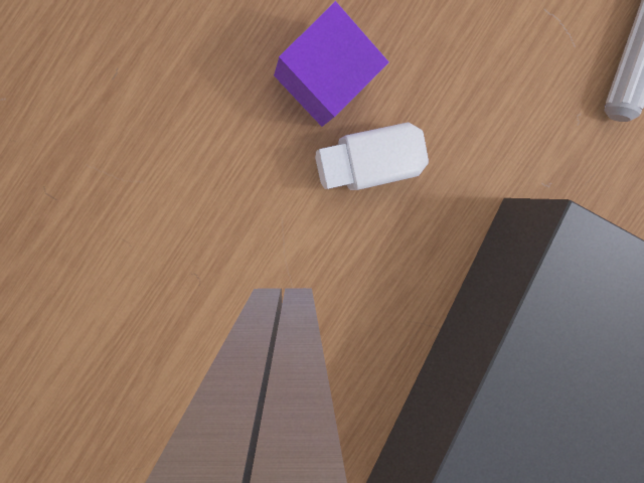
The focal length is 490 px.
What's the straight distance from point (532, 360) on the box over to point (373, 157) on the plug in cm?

10.5 centimeters

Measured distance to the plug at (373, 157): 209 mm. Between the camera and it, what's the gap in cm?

20.9 centimeters

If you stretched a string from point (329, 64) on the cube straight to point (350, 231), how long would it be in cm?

7.7 centimeters

